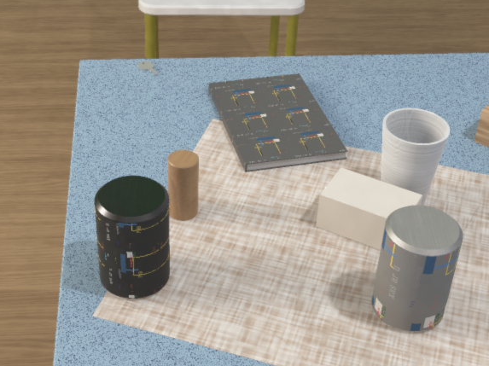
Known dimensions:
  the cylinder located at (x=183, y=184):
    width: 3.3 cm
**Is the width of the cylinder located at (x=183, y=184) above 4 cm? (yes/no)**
no

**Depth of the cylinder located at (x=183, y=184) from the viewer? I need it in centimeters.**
97.5 cm

